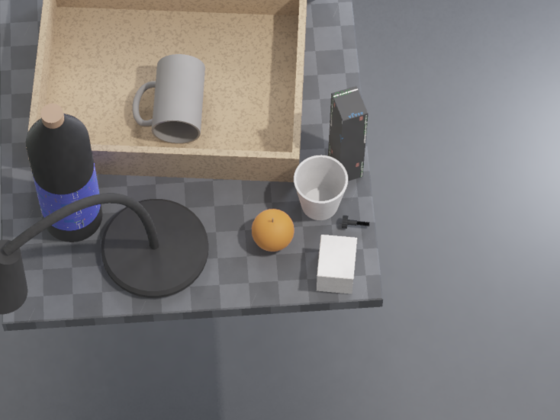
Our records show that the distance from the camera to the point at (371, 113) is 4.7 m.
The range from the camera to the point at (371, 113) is 4.7 m.
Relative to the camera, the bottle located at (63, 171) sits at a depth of 3.4 m.
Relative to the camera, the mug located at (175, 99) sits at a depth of 3.7 m.
